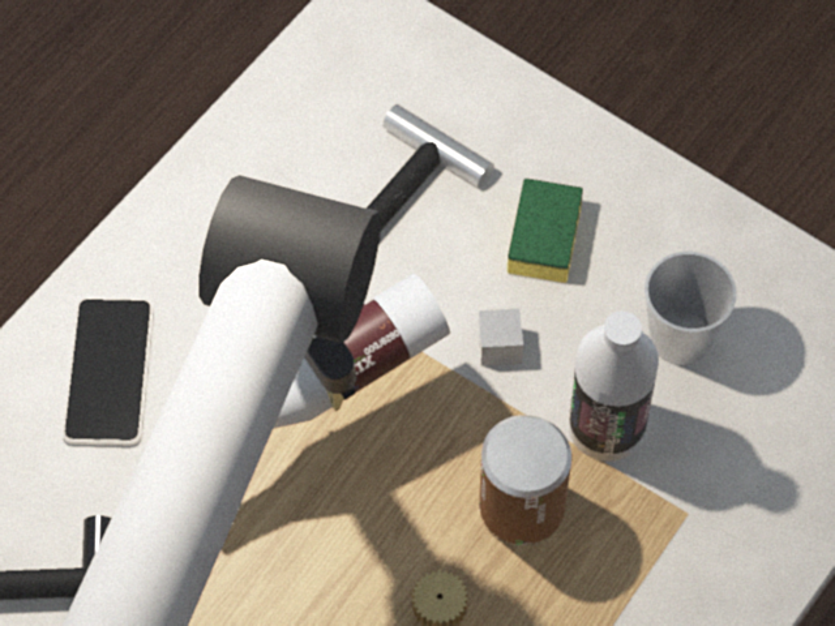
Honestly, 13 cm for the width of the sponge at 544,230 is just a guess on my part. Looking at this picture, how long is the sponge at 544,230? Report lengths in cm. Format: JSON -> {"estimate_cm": 9}
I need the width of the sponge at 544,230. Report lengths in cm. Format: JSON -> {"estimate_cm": 6}
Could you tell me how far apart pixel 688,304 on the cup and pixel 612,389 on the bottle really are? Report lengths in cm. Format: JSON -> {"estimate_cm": 20}
